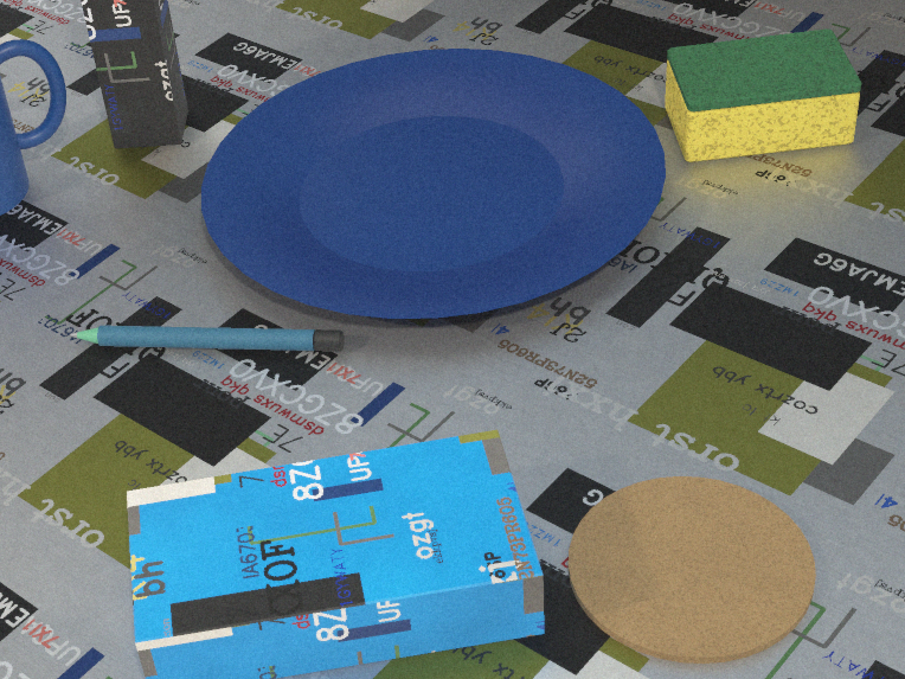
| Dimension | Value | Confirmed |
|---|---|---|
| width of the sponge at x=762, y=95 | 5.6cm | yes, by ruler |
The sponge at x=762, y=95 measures 5.6cm across.
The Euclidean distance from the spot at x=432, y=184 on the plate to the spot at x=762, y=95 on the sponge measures 15.2cm.
